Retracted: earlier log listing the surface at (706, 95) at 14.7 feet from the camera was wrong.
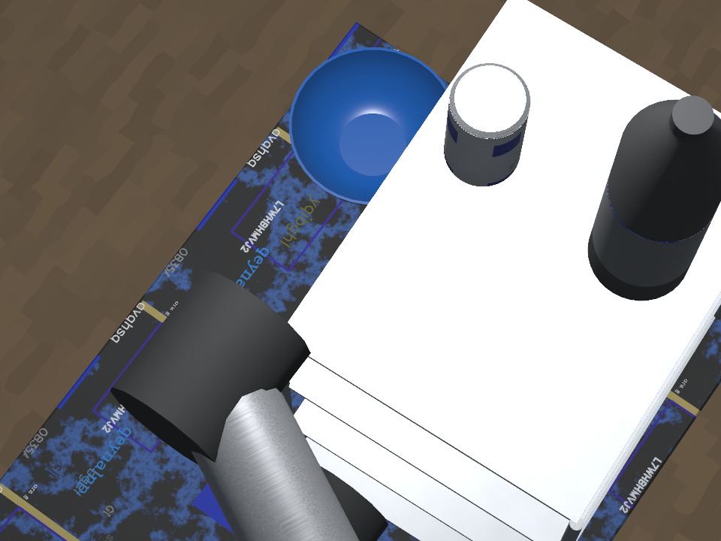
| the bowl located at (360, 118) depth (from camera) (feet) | 7.9 |
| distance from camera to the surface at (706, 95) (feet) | 11 |
